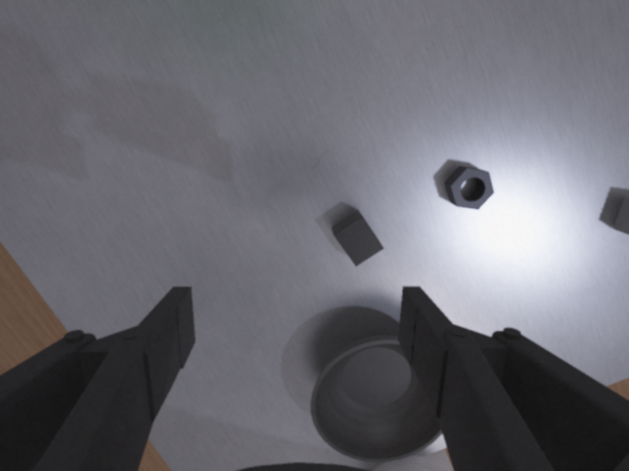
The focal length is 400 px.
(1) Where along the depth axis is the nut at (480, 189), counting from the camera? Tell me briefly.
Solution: Somewhere near 265 mm.
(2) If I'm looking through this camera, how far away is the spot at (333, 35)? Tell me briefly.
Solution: Roughly 241 mm from the viewpoint.
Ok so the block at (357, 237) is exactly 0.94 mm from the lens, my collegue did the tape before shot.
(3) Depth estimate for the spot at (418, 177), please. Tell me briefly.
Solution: 268 mm.
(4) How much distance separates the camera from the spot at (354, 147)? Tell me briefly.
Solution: Looks like 261 mm.
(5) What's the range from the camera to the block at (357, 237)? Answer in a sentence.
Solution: It looks closer to 260 mm, so I'd double-check that 0.94 mm.
